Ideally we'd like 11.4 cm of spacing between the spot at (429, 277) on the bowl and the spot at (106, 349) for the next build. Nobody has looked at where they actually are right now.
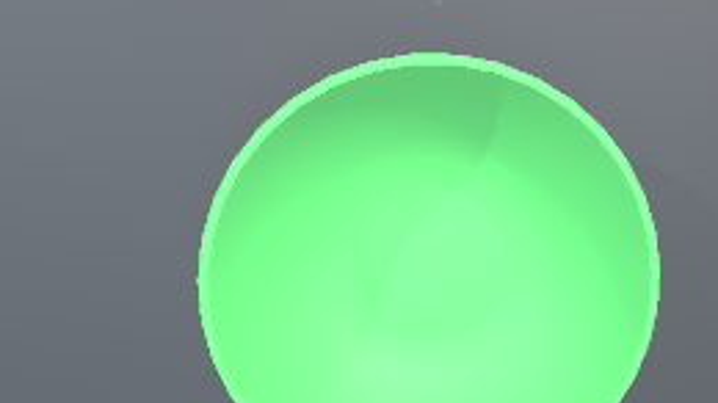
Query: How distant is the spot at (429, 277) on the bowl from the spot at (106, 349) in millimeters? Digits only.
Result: 126
